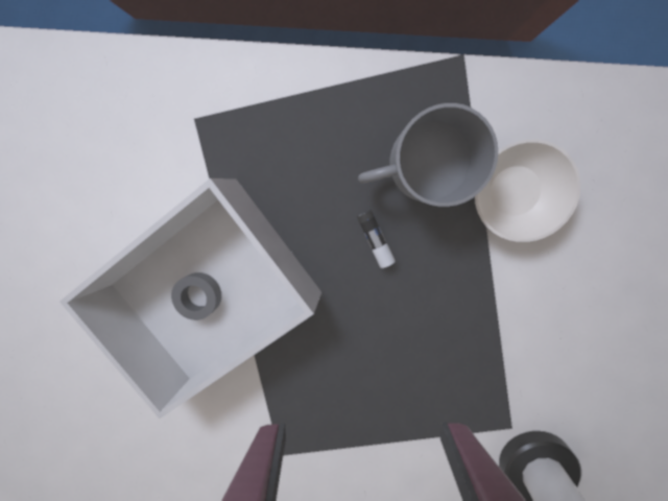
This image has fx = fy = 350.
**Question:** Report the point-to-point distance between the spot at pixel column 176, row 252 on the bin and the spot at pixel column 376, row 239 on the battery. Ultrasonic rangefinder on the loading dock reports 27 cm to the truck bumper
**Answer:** Roughly 24.2 cm

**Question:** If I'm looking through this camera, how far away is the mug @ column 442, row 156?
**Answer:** Roughly 38.7 cm

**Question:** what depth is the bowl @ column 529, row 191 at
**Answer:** Roughly 38.6 cm

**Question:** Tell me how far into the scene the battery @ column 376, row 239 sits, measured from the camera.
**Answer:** Roughly 39.5 cm

